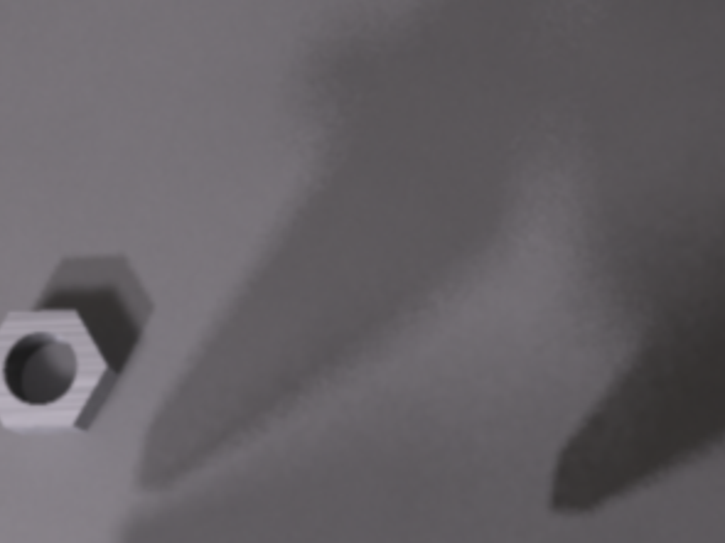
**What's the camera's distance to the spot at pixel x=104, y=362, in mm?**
139

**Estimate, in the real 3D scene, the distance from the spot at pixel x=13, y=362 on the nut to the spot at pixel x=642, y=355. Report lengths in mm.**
89

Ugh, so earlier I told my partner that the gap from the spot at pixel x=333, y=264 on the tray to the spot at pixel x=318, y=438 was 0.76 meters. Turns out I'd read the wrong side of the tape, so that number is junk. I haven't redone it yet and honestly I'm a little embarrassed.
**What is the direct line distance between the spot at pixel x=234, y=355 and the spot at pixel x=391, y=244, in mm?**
28

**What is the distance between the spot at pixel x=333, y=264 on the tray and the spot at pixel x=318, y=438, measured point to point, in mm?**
26

